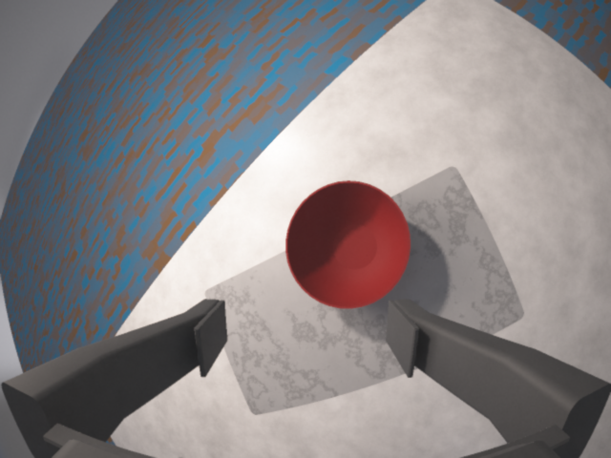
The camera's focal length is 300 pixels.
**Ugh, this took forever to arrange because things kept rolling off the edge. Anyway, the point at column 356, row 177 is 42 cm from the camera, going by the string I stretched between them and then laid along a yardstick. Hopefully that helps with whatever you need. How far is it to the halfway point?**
21 cm

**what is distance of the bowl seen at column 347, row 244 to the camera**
About 40.9 cm

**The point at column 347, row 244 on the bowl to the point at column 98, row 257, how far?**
About 177 cm

